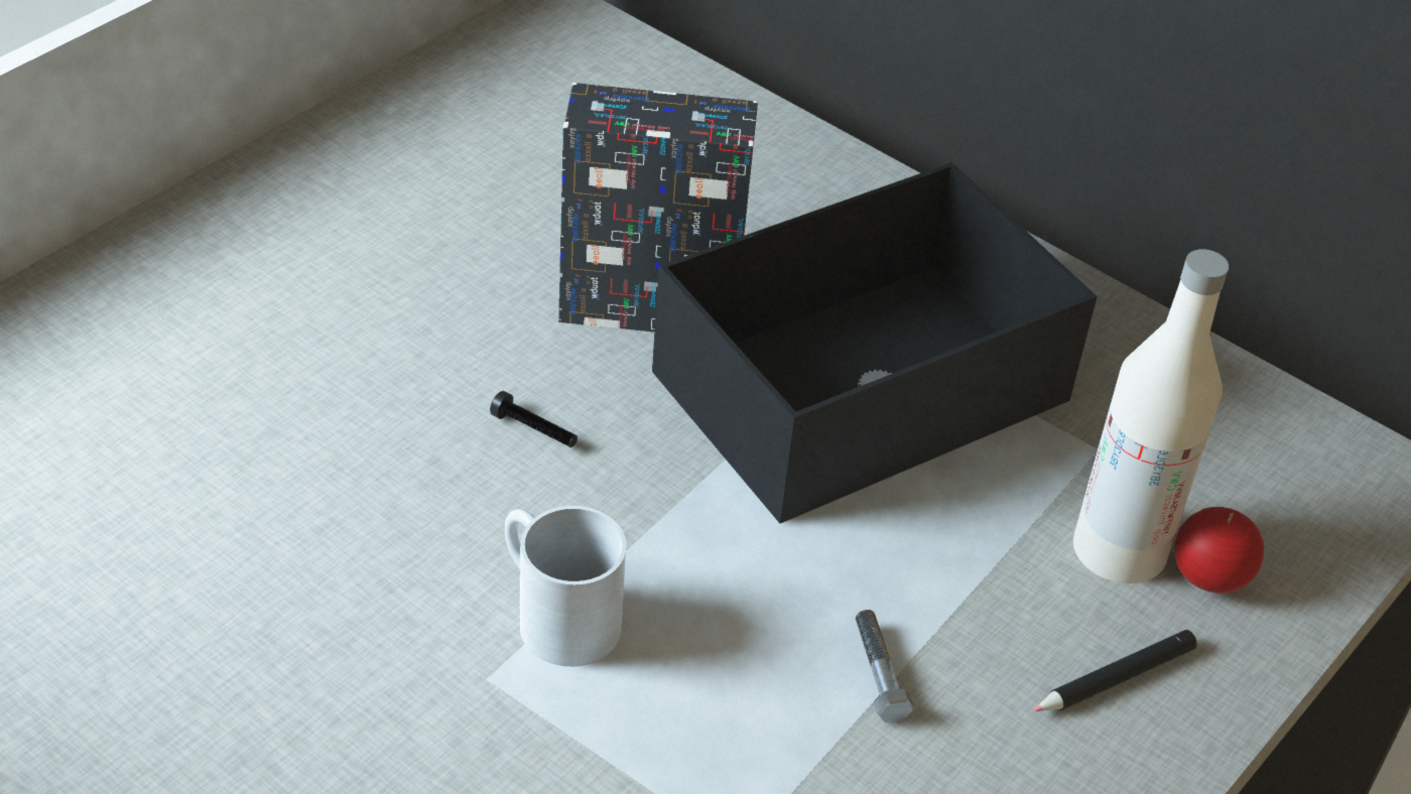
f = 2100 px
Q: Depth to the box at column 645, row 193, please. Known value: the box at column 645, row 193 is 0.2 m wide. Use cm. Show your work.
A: Physical size: about 20.0 cm, as given
Edge pixels: (562, 202), (745, 220)
Size in the image = sqrt((745 - 562)^2 + (220 - 202)^2) = 184 px
Depth = focal length * physical size / size in the image = 2100 * 20.0 / 184 = 228.3 cm
